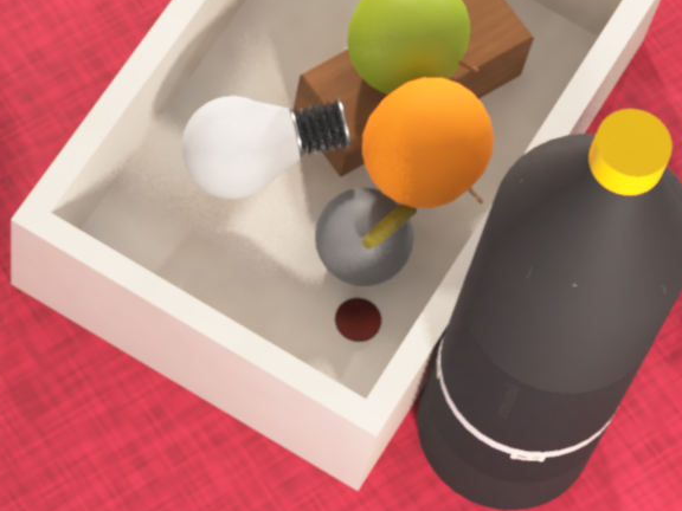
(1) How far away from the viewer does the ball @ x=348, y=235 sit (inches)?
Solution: Around 52.9 inches
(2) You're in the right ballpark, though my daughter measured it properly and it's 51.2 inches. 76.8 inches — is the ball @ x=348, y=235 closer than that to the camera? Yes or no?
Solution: Yes
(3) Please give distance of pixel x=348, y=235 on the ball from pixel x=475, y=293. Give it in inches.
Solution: Around 6.2 inches
